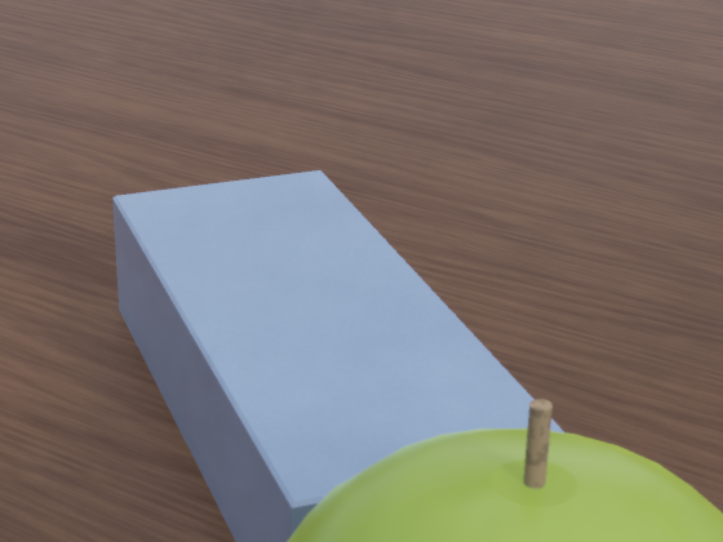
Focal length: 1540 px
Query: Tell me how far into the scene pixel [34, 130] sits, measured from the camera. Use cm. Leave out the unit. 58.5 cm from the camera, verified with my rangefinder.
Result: 58.5
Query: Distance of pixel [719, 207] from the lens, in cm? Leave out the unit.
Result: 52.7
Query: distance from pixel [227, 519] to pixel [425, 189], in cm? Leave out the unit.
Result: 21.4
